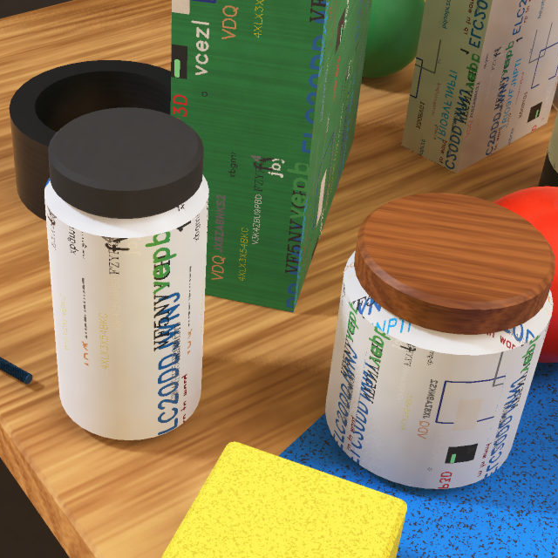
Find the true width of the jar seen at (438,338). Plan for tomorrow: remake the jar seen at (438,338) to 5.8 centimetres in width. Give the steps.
Distance from the camera ≈ 39.7 cm
Endpoints: (338, 310), (534, 369)
Size in the image = √((534 − 338)² + (369 − 310)²) = 205 px
Focal length ≈ 1060 px
True size = distance from the camera × size in the image / focal length = 39.7 × 205 / 1060 = 7.7 cm
